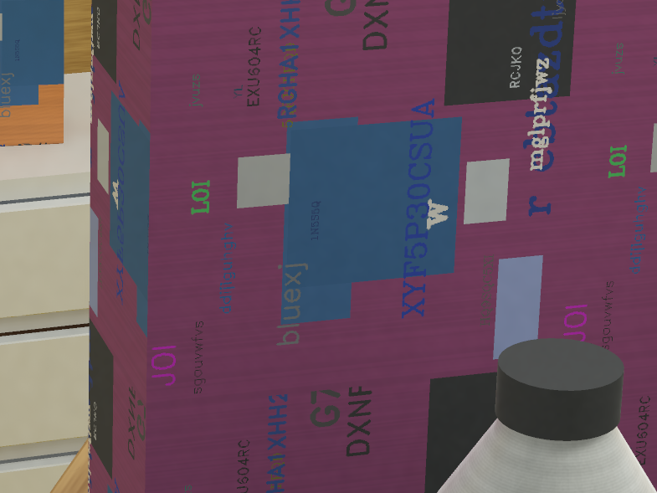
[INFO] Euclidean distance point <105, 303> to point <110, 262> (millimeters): 15
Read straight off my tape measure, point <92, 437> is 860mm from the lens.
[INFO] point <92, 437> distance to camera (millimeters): 860
